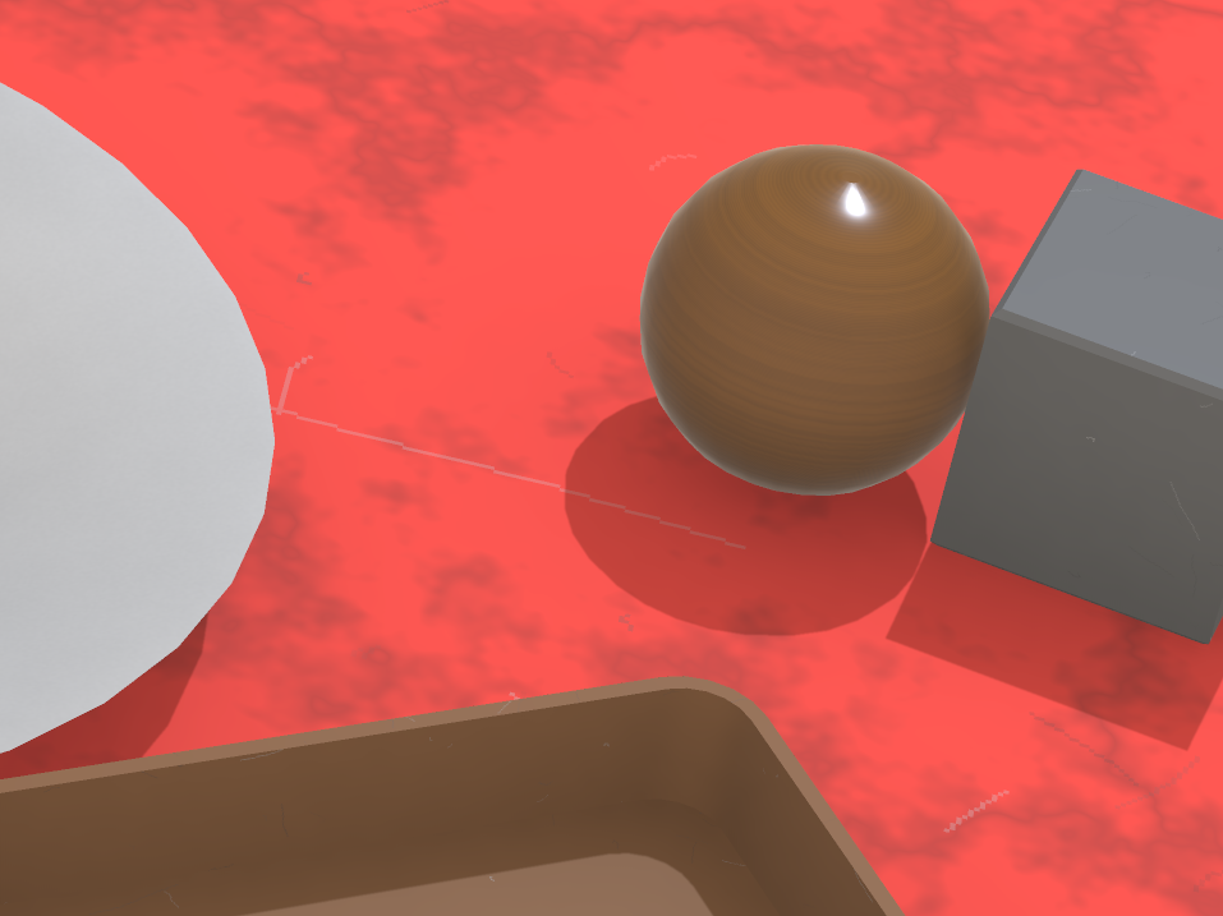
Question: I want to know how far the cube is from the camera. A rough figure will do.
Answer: 104 centimeters

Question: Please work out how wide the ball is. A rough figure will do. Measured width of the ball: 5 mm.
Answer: It looks closer to 5 centimeters, so I'd double-check that 5 mm.

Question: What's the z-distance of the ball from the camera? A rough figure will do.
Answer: 104 centimeters

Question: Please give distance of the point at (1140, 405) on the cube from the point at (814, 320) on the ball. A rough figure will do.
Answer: 5 centimeters

